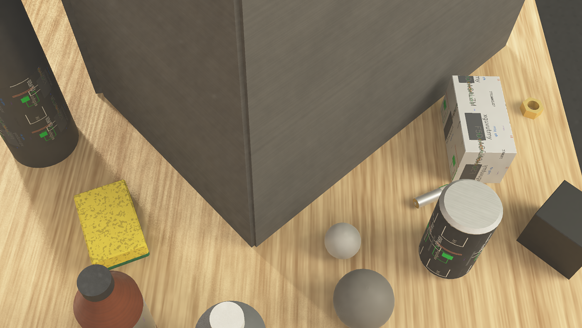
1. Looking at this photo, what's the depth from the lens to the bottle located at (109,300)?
around 56 cm
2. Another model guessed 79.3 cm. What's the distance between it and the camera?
around 56 cm
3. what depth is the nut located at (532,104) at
around 87.3 cm
